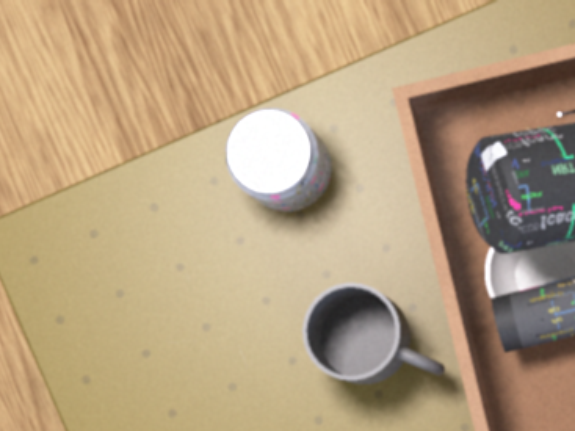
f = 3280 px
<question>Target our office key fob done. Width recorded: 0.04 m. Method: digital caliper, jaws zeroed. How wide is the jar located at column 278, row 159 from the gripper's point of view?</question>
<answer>About 0.07 m</answer>
